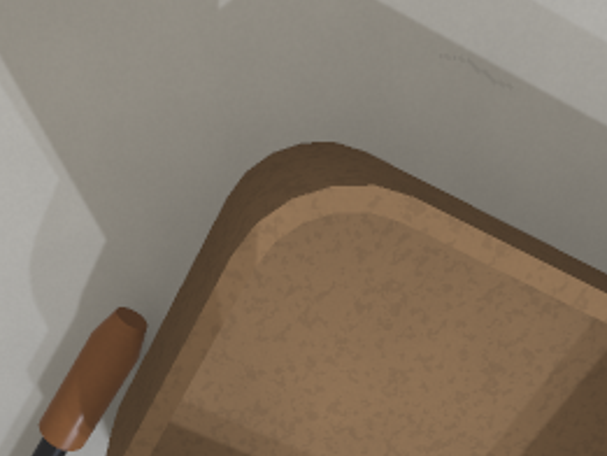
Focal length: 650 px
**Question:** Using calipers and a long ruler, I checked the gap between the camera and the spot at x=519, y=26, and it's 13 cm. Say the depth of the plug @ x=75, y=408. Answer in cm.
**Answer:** 13 cm.

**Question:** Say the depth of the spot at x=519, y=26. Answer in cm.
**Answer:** 13 cm from the camera.

